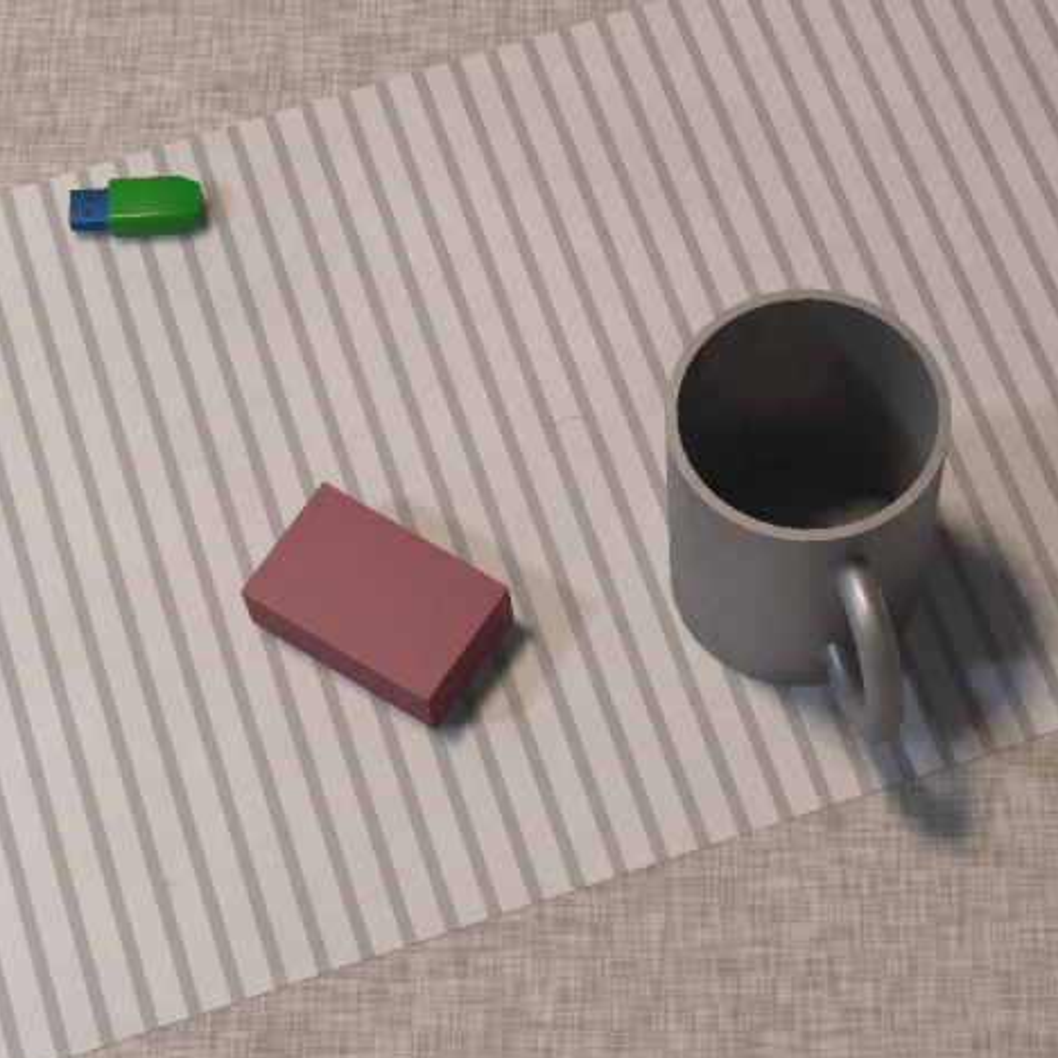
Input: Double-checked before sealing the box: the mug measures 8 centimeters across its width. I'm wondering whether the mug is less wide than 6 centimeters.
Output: No.
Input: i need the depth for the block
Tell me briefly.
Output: 80 centimeters from the camera.
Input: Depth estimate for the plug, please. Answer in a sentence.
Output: The camera is 88 centimeters from the plug.
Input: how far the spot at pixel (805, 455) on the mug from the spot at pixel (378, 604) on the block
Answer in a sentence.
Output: It comes to 15 centimeters.
